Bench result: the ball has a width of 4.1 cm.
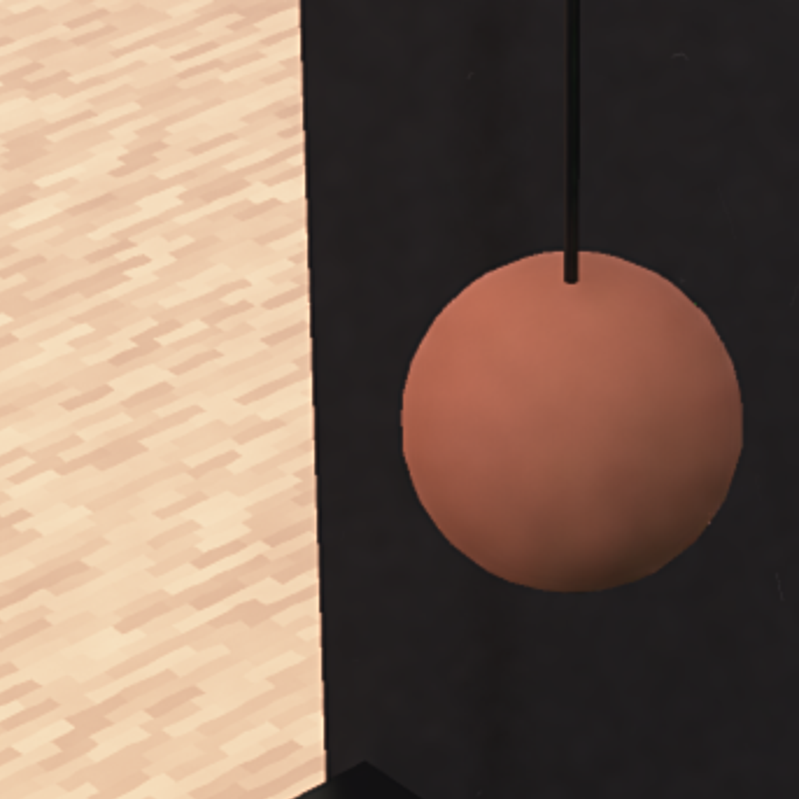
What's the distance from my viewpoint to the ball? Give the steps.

Actual size = 4.1 cm (from the question)
Edge pixels: (404, 421), (741, 421)
Size in pixels = 741 - 404 = 337 px
Focal length: about 4870 px
Distance = focal length * actual size / size in pixels = 4870 * 4.1 / 337 = 59.2 cm
